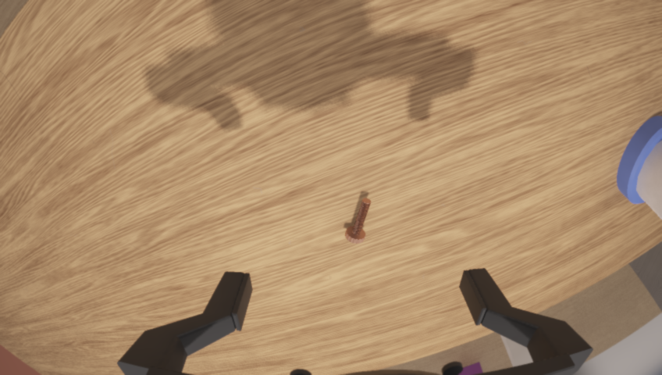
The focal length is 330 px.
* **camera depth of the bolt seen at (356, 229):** 22.2 centimetres
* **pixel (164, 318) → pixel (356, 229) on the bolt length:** 23.5 centimetres
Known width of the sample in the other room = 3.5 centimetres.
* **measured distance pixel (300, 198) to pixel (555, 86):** 19.1 centimetres
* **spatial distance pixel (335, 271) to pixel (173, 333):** 18.1 centimetres
